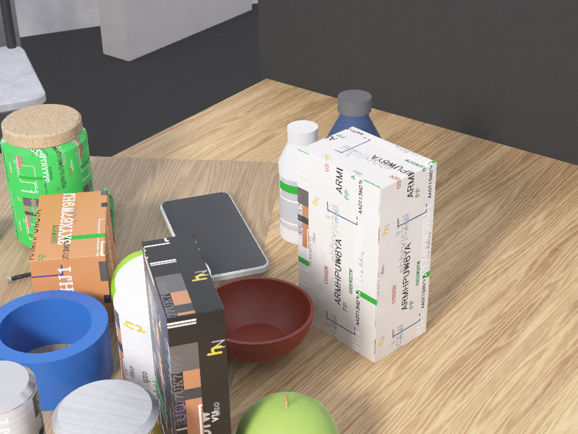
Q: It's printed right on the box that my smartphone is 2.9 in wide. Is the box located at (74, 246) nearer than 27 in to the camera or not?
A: Nope
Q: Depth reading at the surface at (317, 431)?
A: 27.4 in
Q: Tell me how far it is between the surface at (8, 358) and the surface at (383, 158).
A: 13.2 in
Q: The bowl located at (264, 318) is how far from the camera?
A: 35.5 in
